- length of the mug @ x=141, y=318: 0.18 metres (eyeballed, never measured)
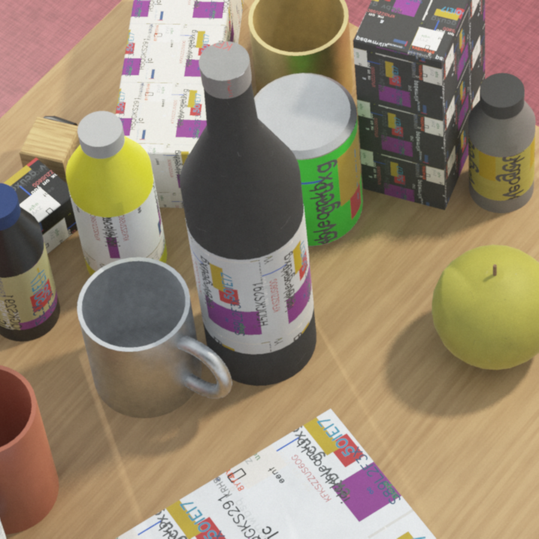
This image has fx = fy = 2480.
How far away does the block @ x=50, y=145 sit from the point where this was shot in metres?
around 1.78 metres

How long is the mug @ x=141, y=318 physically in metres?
around 0.11 metres

